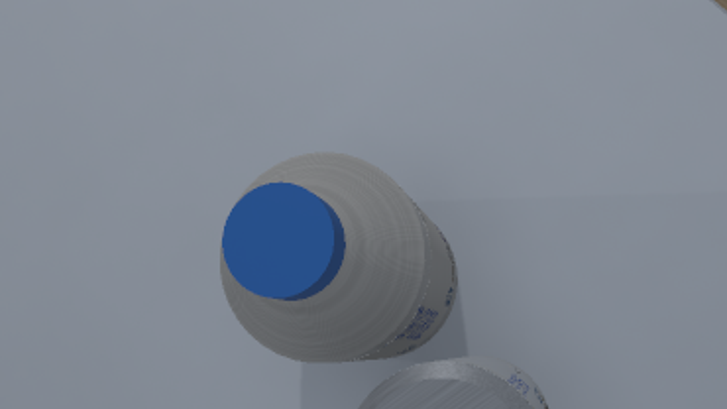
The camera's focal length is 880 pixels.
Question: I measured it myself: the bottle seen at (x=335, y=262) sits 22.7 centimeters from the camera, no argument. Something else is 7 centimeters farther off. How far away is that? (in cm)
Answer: 29.7 centimeters

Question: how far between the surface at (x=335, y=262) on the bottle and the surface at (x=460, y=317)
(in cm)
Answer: 13.8 centimeters

